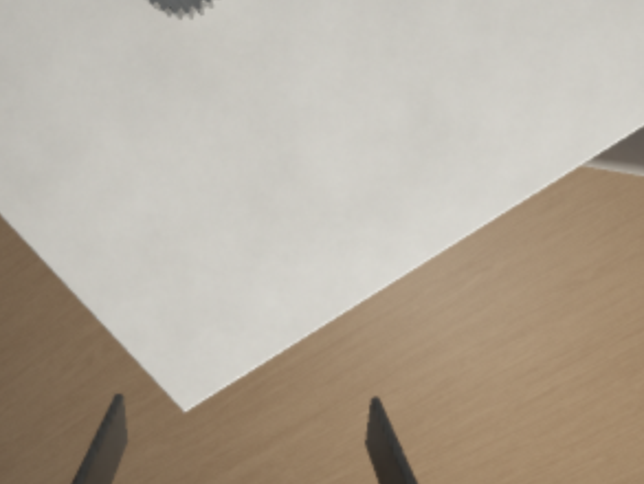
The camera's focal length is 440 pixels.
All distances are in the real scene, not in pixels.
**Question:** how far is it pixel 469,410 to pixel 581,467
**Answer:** 17 inches.

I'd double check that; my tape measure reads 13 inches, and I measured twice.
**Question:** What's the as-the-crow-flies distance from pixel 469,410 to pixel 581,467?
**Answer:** 13 inches.

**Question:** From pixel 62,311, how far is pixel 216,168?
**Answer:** 32.9 inches.

